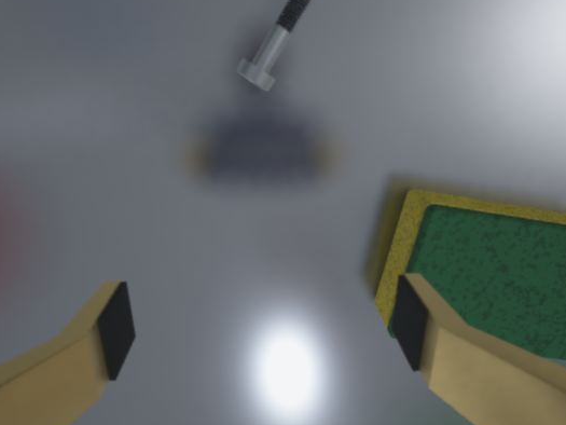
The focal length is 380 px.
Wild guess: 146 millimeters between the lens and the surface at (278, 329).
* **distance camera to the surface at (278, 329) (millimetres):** 206
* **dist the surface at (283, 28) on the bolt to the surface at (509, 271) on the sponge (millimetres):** 138
